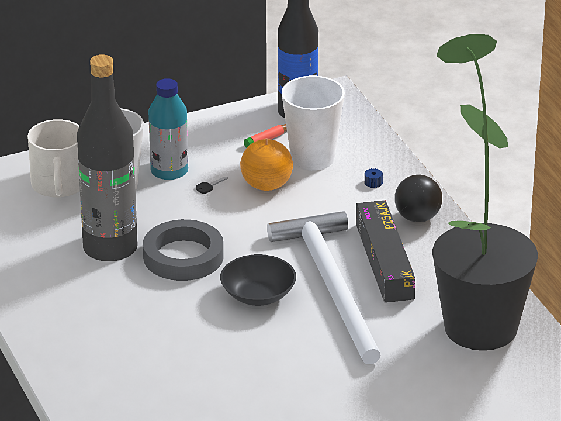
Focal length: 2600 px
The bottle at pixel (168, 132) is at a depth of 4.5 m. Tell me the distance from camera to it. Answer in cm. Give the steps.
Depth ~ 450.0 cm (as stated)
Answer: 450.0 cm
